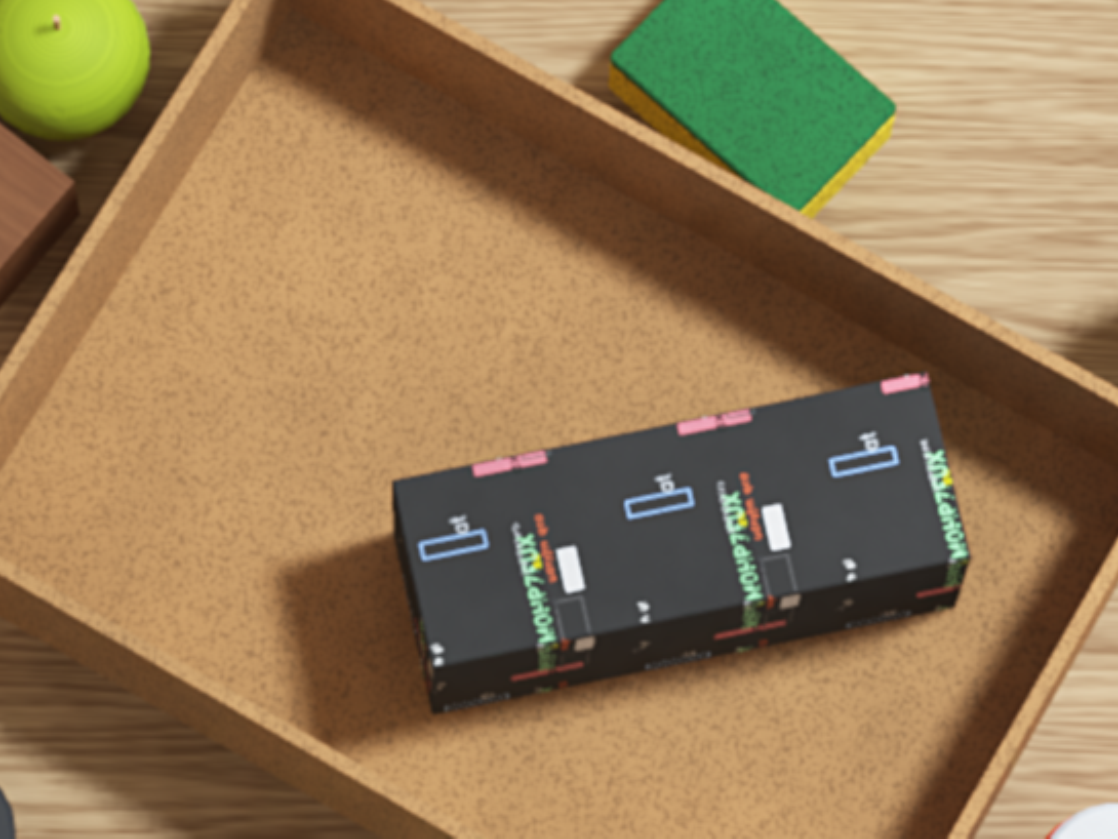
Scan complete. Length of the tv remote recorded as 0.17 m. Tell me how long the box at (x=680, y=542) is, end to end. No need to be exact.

Roughly 0.2 m.

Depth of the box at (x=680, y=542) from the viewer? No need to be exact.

Roughly 2.3 m.

